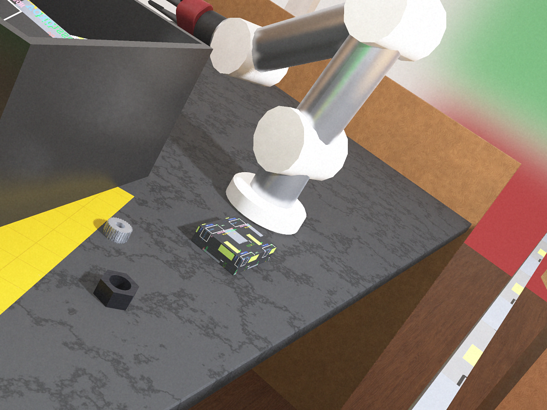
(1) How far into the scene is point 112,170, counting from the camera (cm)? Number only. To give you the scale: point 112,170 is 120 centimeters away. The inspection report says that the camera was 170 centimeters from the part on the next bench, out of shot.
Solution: 120
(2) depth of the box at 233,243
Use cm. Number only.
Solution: 122.5
